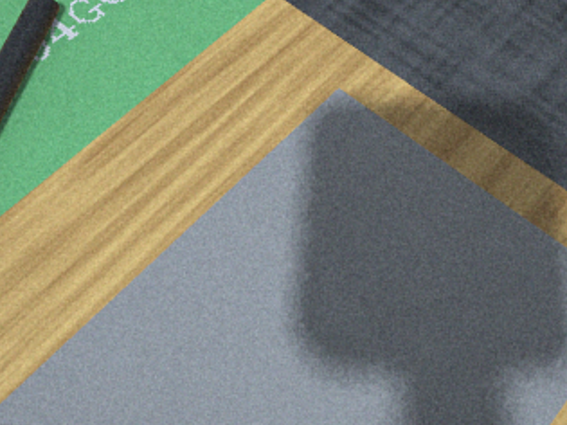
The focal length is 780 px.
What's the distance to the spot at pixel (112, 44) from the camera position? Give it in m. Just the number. 0.147
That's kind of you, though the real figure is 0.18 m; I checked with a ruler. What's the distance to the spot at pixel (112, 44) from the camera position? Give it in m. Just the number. 0.18
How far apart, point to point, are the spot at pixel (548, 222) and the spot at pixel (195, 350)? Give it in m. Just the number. 0.074
